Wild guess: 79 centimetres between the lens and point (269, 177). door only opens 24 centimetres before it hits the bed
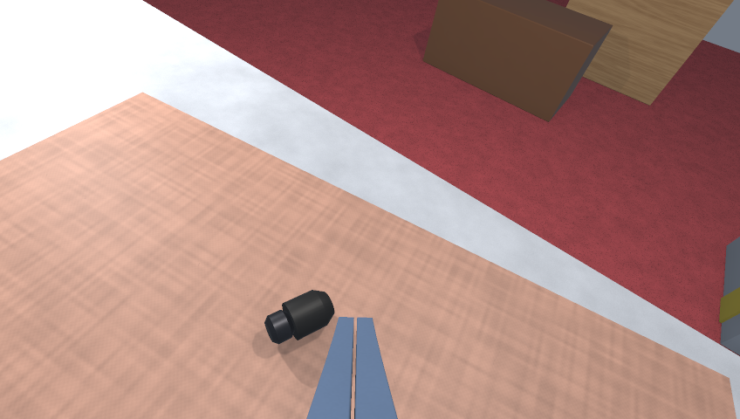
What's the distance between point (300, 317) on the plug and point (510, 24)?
roughly 202.5 centimetres
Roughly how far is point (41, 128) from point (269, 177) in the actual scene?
roughly 20.5 centimetres
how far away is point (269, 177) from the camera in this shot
roughly 33.2 centimetres
